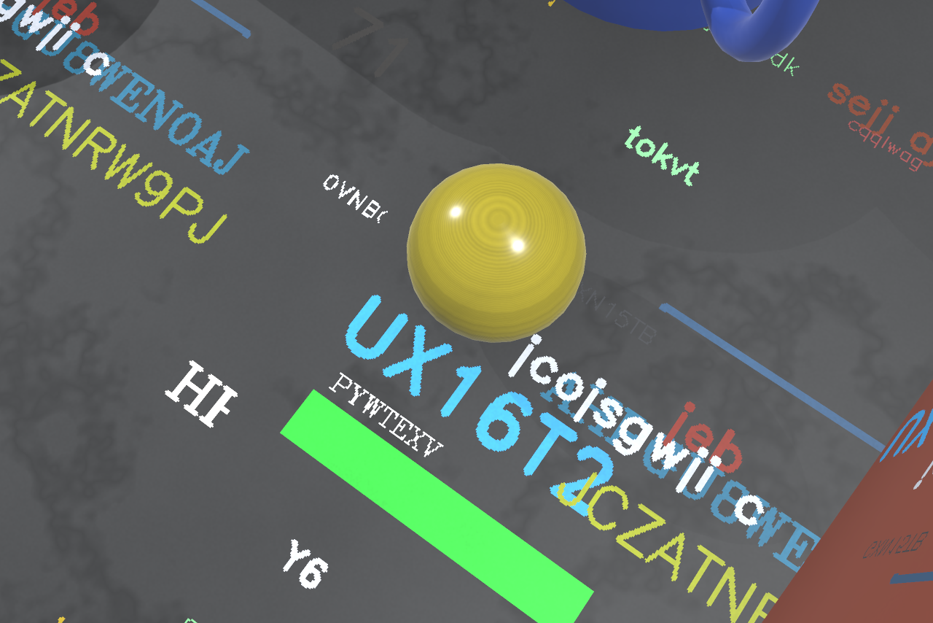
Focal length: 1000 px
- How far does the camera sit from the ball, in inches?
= 8
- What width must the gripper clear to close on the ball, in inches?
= 1.5
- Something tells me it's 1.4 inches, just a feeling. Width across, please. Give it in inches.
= 1.5
